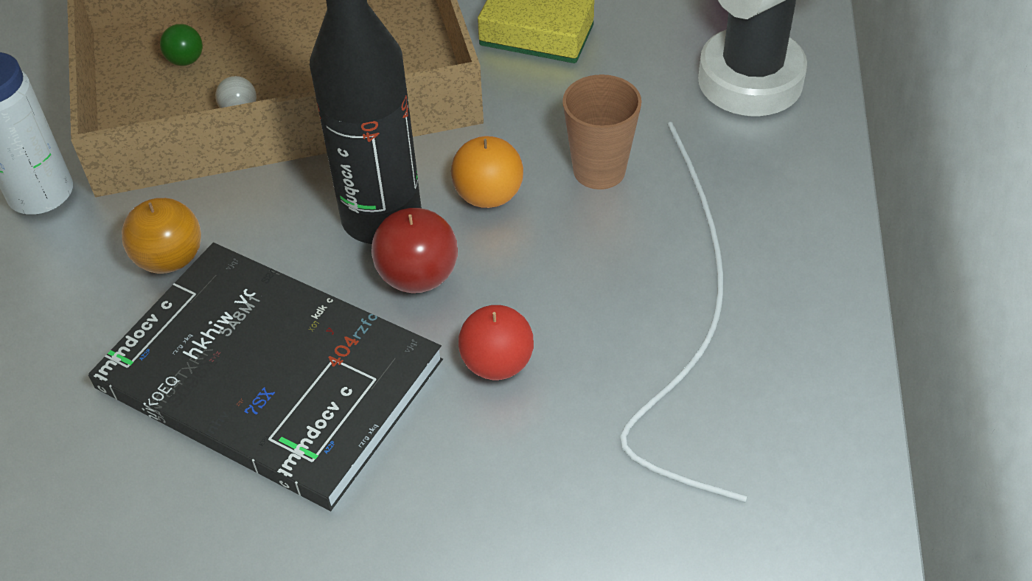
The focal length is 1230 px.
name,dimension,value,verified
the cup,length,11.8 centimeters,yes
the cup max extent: 11.8 centimeters
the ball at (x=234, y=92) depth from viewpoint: 136.6 centimeters
